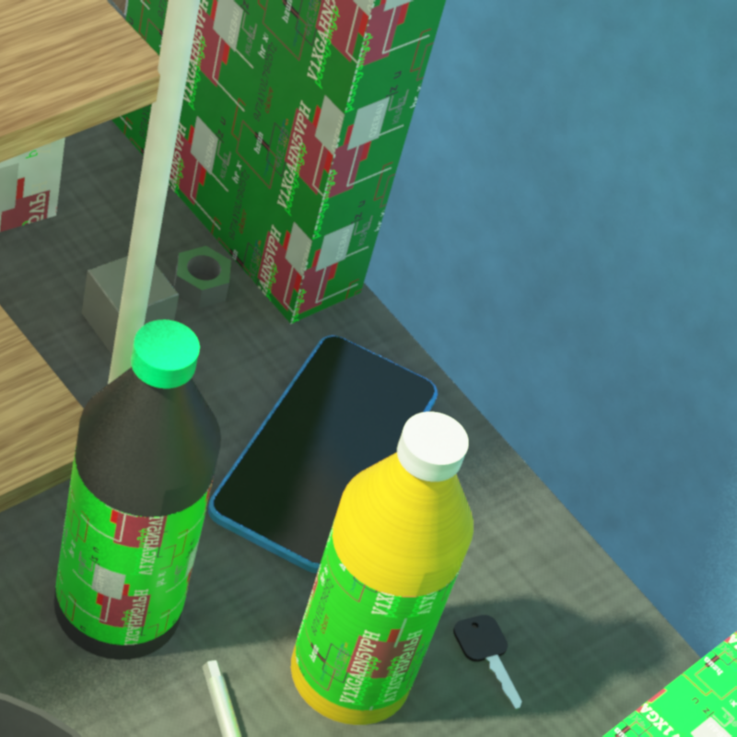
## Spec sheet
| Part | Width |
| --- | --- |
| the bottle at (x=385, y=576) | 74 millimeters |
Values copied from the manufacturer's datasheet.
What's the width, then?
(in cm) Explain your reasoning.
Actual span = 7.4 cm, as given
Answer: 7.4 cm
